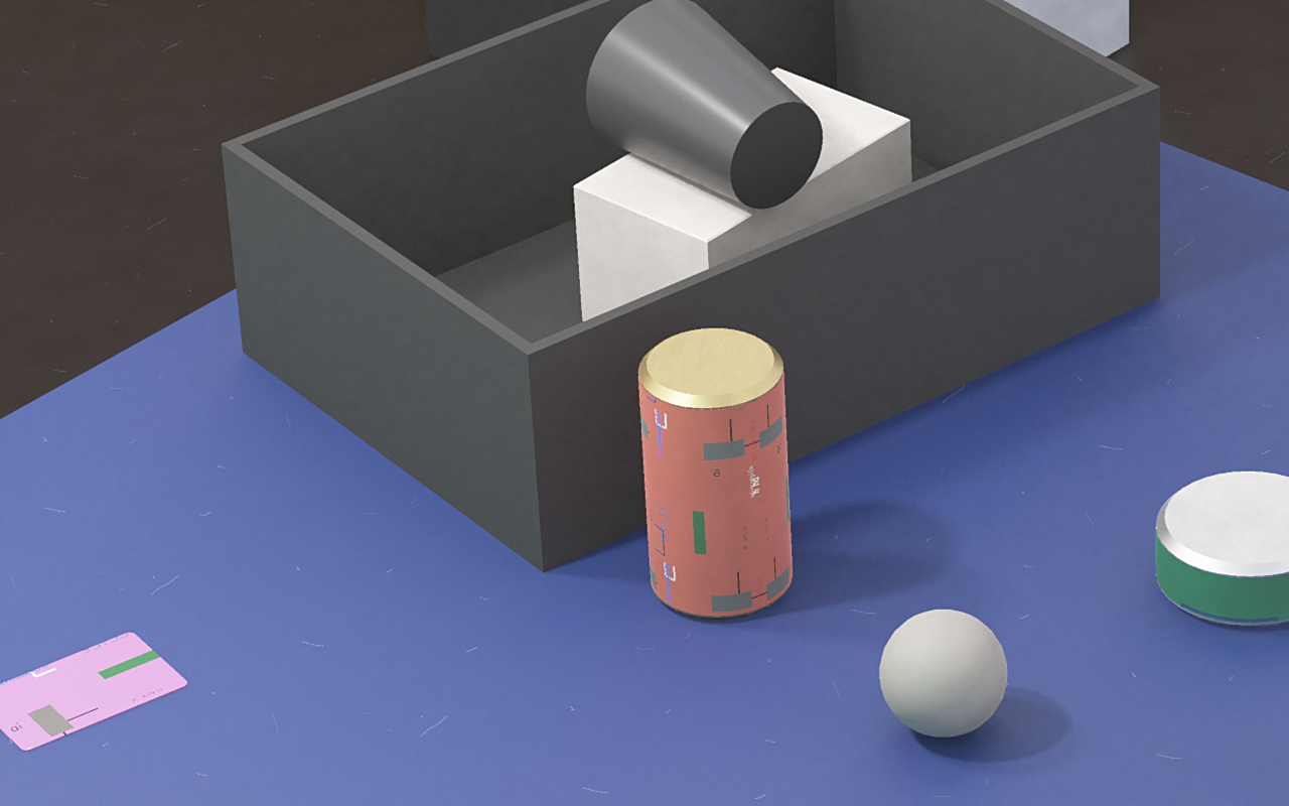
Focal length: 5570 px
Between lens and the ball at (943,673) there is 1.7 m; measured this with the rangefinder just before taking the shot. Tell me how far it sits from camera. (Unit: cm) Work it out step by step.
Depth ≈ 170.0 cm (from the question)
Answer: 170.0 cm
